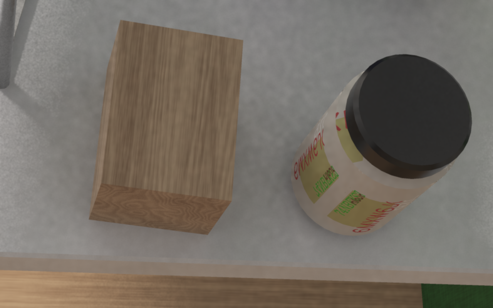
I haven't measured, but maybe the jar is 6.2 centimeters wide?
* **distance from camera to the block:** 51.9 centimeters
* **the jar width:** 6.1 centimeters
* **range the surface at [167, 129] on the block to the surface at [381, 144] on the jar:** 10.1 centimeters
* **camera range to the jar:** 49 centimeters
